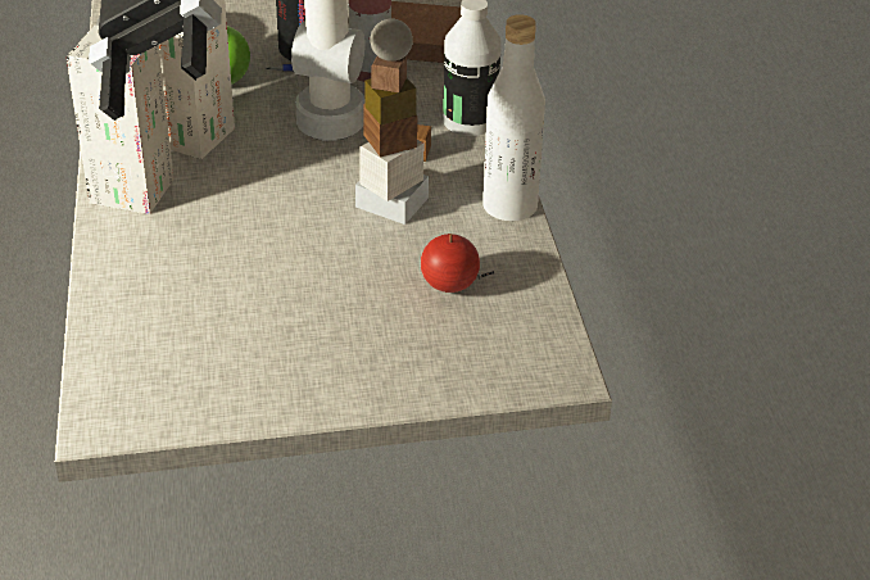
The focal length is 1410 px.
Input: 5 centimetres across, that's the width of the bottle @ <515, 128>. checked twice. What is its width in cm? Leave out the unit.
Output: 5
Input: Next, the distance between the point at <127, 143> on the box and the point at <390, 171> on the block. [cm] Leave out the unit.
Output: 24
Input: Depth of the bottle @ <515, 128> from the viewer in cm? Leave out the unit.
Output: 124
